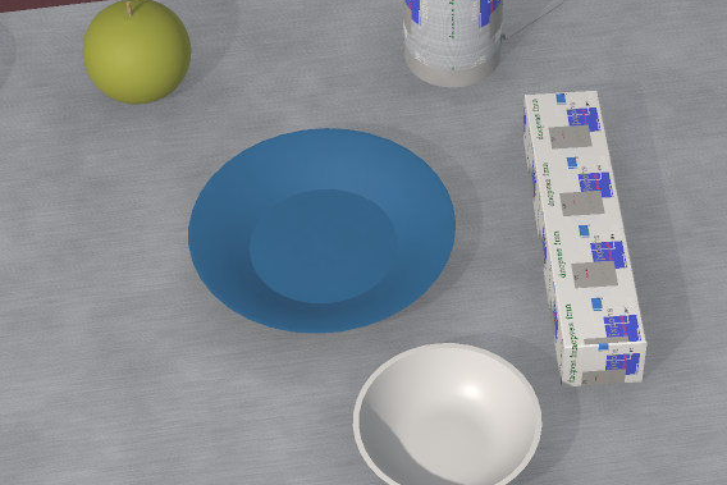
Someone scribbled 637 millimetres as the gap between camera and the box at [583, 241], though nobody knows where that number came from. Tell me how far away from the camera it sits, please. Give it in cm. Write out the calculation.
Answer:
True span ≈ 4.7 cm
Opposite edges: (540, 244), (625, 231)
Span in pixels = √((625 − 540)² + (244 − 231)²) = 86 px
Focal length ≈ 1800 px
Depth = focal length × true span / span in pixels = 1800 × 4.7 / 86 = 98.4 cm
